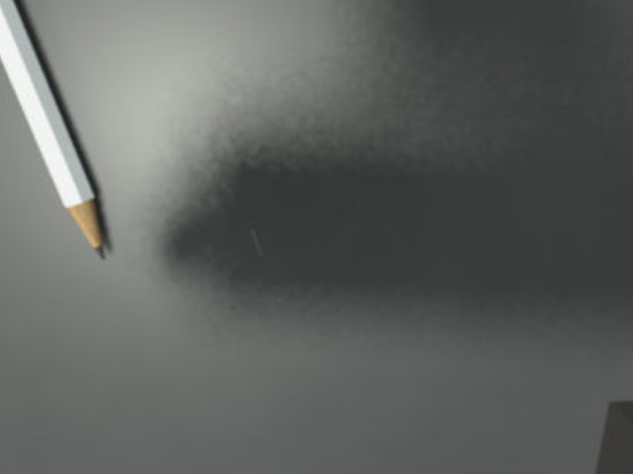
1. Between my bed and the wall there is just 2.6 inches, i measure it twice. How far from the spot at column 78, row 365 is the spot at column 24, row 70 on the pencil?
3.5 inches
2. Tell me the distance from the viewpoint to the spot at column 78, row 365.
7.3 inches
